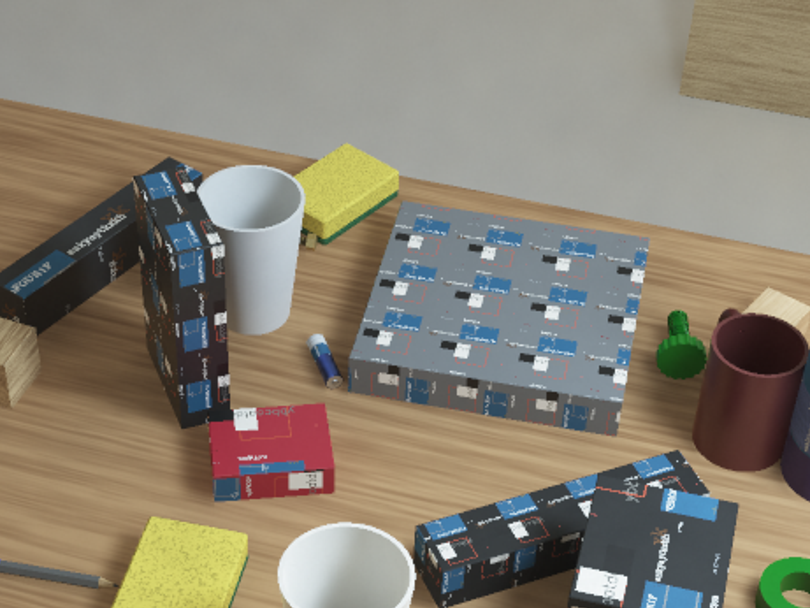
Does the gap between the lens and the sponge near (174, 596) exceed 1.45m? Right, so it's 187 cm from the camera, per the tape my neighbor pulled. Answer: Yes.
